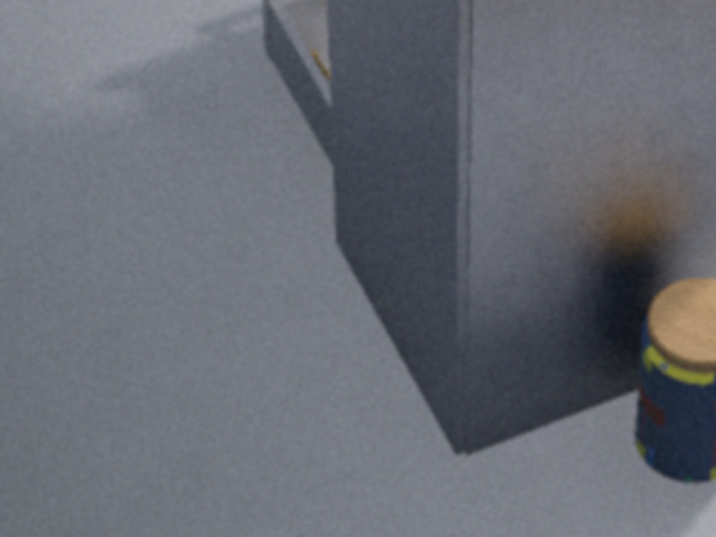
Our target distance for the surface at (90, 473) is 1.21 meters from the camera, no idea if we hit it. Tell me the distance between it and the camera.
about 2.52 meters
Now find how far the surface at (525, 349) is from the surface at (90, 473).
about 0.34 meters
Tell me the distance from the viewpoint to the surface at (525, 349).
about 2.45 meters
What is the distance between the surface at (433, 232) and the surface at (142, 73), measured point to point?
about 0.47 meters
